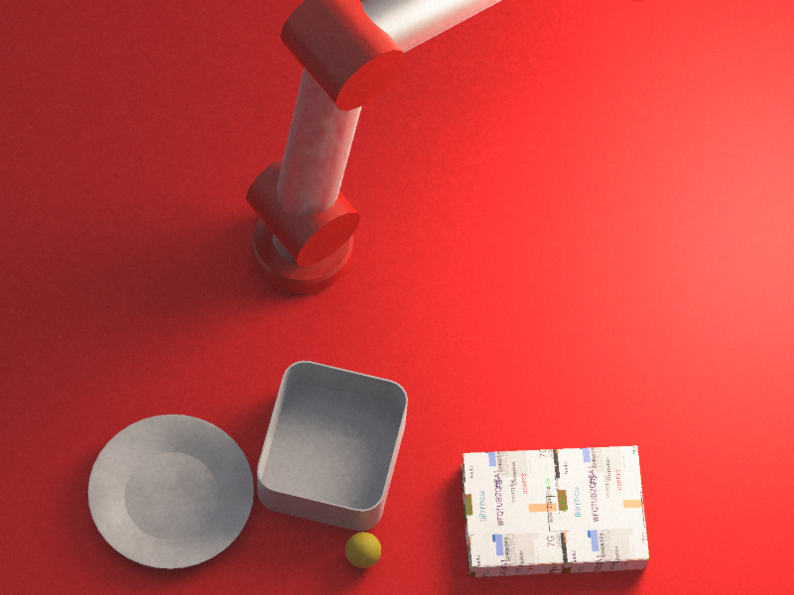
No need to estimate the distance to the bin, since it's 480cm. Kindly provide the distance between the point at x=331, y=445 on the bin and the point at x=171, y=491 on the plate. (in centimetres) 28cm
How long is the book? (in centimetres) 30cm.
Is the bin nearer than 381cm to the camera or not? no
